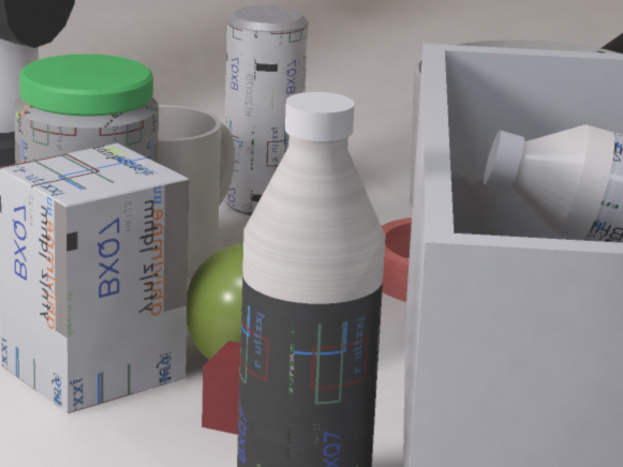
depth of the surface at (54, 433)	96 centimetres
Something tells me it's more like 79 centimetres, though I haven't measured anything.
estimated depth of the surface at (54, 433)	96 centimetres
